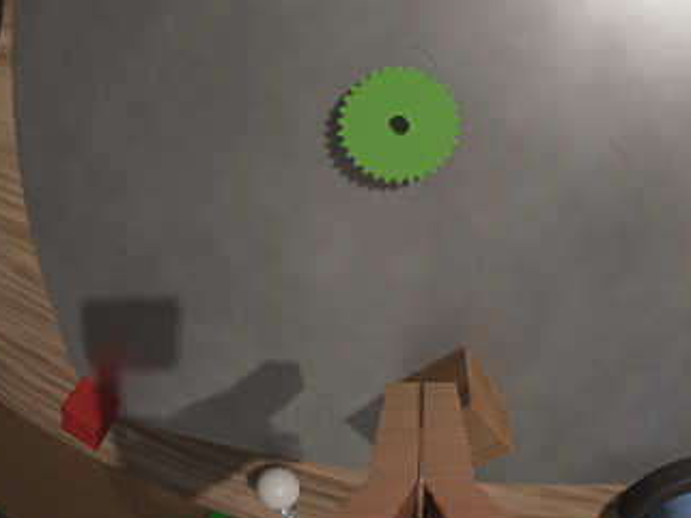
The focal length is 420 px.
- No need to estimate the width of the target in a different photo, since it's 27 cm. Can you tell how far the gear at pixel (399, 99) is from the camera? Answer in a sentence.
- The depth is 13.2 cm.
